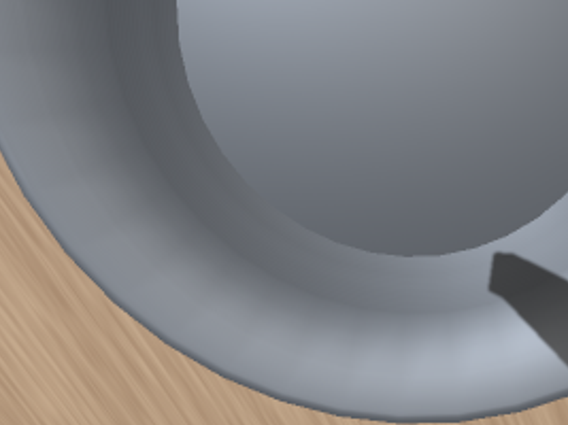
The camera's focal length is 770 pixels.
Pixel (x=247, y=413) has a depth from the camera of 24.7cm.
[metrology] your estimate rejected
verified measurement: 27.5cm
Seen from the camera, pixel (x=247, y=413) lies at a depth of 27.5cm.
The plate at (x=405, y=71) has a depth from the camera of 21.3cm.
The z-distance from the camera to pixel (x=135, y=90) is 22.9cm.
